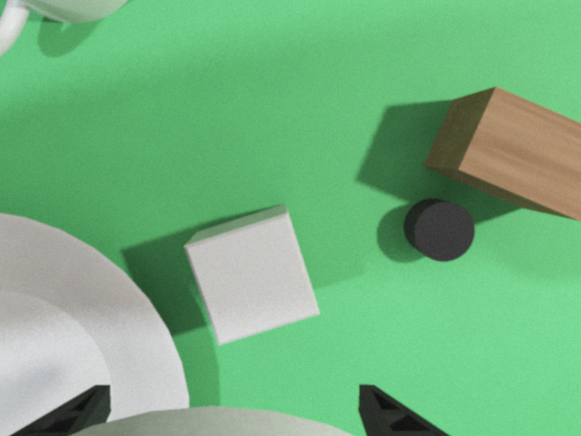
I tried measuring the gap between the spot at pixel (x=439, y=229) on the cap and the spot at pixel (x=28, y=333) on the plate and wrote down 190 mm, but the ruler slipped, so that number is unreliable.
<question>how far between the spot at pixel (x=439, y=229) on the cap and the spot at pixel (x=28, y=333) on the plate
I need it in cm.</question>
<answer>approximately 22.2 centimeters</answer>
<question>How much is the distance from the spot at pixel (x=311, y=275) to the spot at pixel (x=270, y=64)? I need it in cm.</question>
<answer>approximately 11.2 centimeters</answer>
